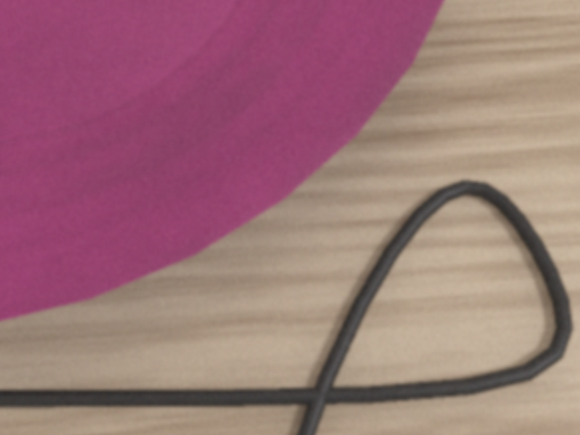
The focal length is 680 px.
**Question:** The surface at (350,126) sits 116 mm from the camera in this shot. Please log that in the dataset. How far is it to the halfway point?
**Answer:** That comes to 58 mm.

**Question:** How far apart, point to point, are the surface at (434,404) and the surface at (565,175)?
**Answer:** I get 52 mm.

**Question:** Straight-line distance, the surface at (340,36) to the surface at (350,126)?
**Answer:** 23 mm

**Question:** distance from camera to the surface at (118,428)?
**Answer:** 115 mm.

